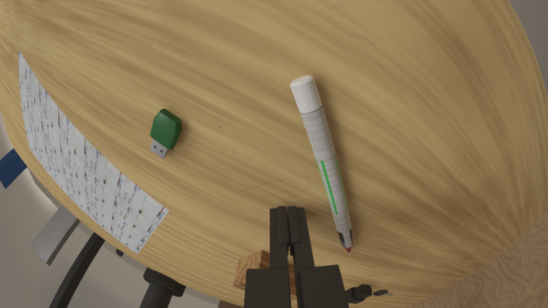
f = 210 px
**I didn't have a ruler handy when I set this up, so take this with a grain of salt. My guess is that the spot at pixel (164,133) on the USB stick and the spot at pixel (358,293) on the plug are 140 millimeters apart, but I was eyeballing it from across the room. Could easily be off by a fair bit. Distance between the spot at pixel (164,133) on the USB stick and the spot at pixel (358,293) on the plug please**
About 260 millimeters.

